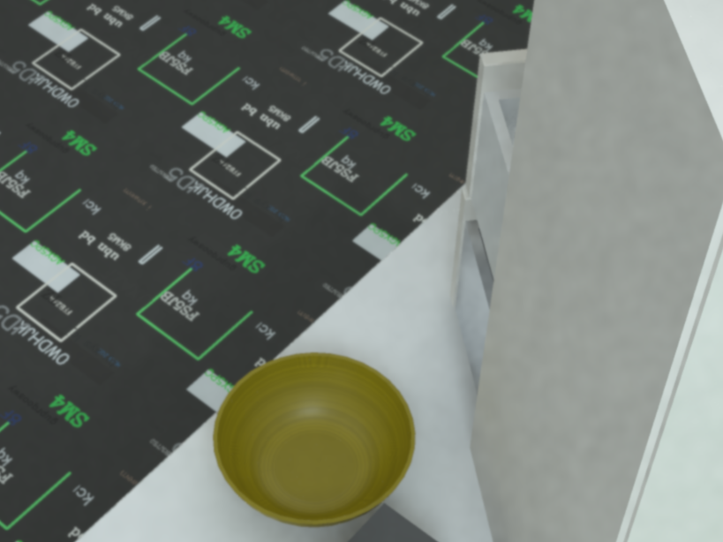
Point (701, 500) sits 0.734 meters from the camera.
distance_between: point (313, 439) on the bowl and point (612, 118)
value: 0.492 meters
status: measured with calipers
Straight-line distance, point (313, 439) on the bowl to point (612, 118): 0.492 meters.
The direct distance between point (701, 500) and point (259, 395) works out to 0.444 meters.
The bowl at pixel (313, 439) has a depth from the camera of 1.089 meters.
